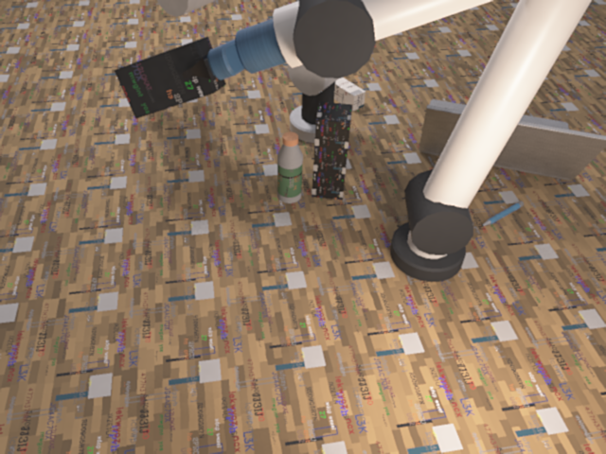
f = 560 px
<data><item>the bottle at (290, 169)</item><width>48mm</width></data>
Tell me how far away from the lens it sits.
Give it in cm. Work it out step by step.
True size = 4.8 cm (given)
Opposite edges: (277, 167), (302, 167)
Apparent size = 302 - 277 = 25 px
Depth = focal length * true size / apparent size = 560 * 4.8 / 25 = 107.5 cm
